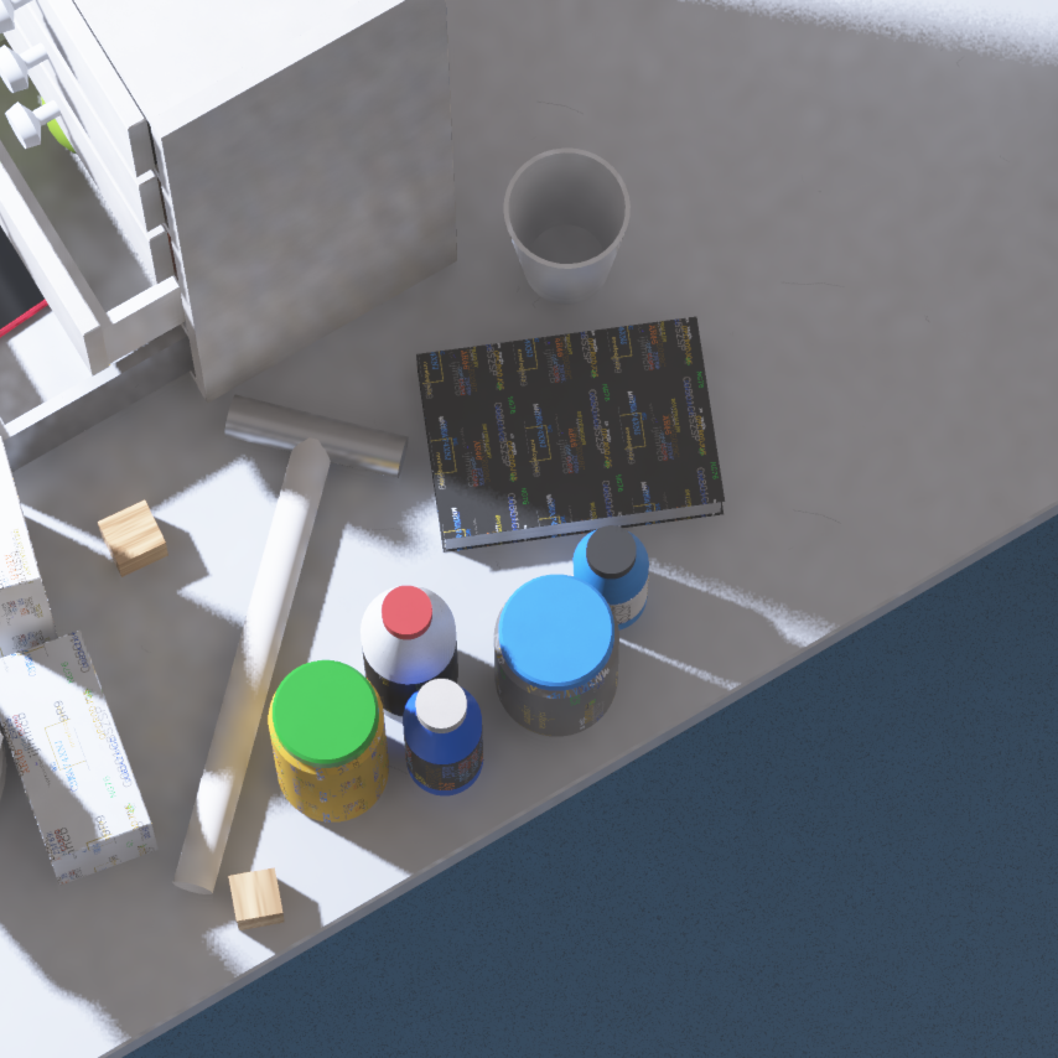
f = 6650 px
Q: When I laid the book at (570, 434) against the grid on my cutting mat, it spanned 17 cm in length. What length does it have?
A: 17 cm
